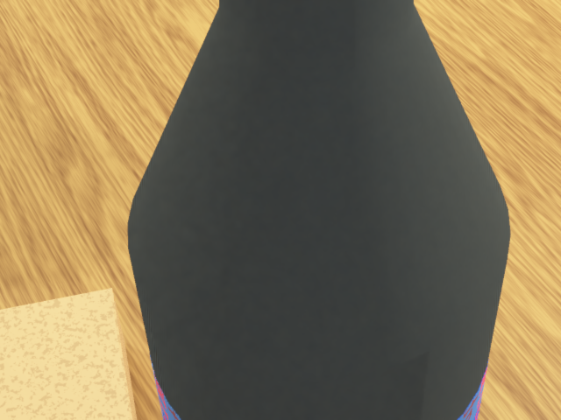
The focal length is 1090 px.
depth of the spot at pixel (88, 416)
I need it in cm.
roughly 36.4 cm
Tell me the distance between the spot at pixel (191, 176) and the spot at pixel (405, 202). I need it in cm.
roughly 3.7 cm
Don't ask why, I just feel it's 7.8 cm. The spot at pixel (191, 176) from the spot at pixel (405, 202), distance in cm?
roughly 3.7 cm
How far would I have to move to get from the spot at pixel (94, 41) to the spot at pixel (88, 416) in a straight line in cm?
roughly 24.6 cm
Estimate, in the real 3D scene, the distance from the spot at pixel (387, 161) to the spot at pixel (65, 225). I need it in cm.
roughly 31.2 cm
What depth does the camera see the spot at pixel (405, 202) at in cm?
roughly 18.2 cm
